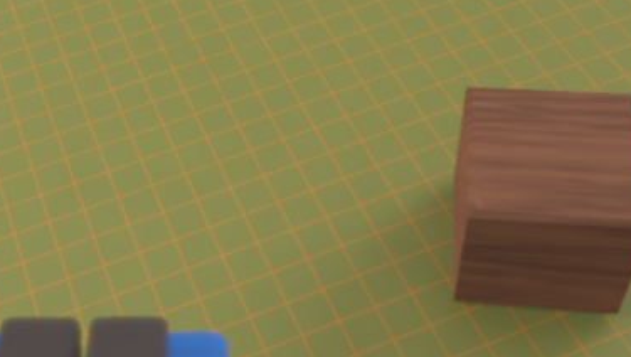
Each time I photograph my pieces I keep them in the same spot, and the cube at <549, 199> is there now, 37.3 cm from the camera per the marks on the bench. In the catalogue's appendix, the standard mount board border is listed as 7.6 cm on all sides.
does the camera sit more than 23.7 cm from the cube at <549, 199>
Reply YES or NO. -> YES.
